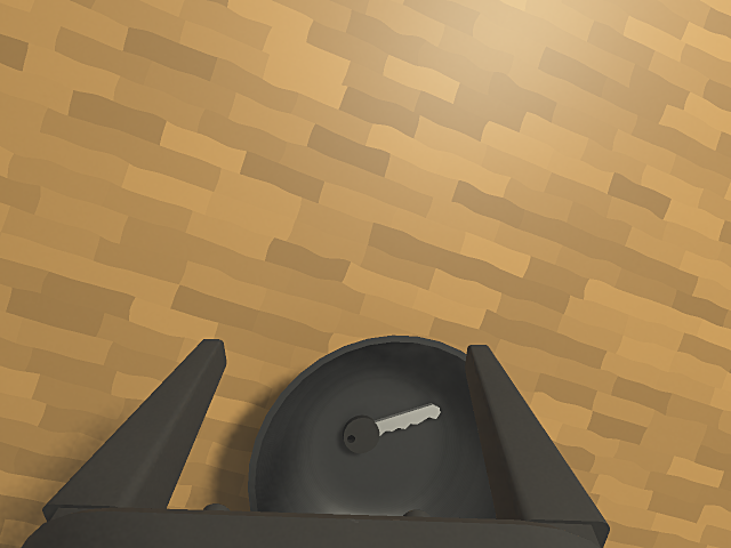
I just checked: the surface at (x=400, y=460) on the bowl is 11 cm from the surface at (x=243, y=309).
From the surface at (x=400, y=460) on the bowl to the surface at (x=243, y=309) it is 11 cm.
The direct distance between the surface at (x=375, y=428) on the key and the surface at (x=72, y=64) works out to 21 cm.
